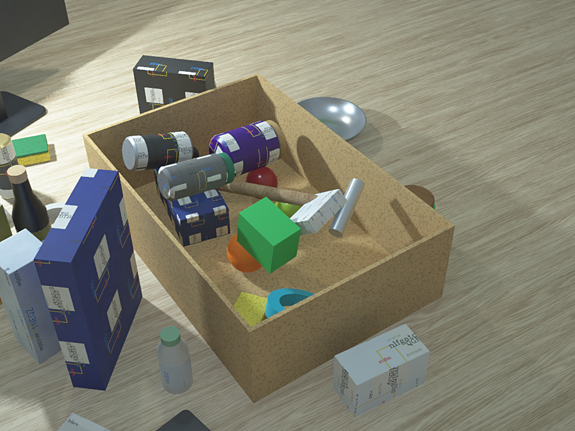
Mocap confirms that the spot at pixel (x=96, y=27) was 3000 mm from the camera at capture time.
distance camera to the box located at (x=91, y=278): 1535 mm.
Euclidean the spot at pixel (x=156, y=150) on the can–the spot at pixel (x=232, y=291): 422 mm.
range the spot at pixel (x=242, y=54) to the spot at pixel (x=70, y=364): 1535 mm.
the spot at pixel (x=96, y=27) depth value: 3000 mm.
